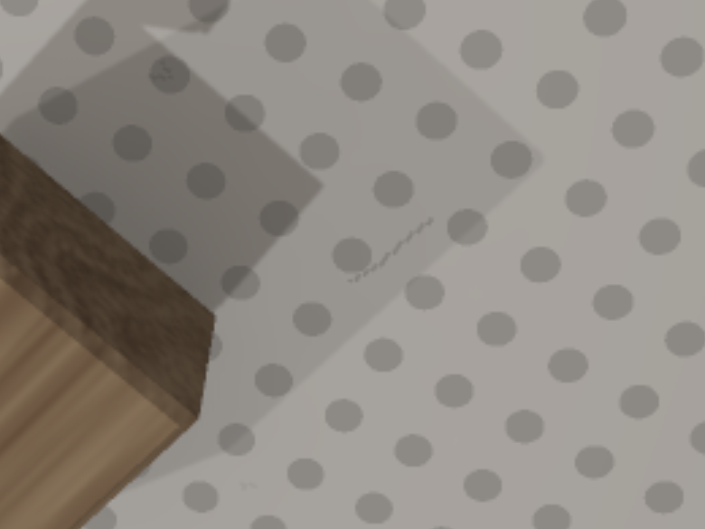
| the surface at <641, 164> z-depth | 191 mm |
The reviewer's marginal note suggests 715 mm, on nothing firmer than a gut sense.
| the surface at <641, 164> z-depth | 191 mm |
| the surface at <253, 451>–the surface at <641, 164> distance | 51 mm |
